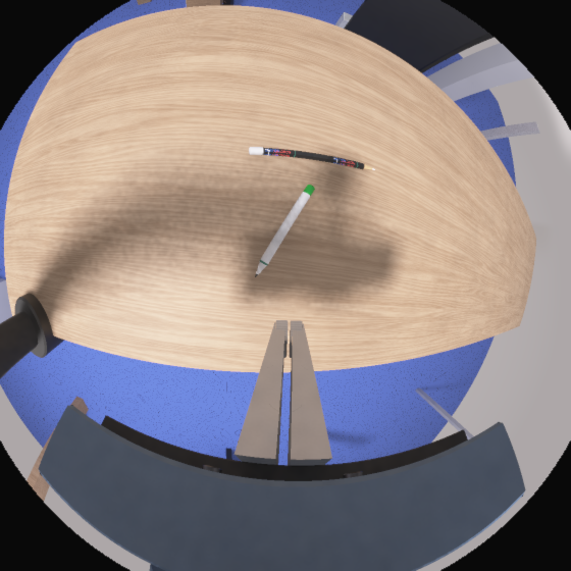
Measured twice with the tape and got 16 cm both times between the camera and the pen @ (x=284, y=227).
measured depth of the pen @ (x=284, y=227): 16 cm
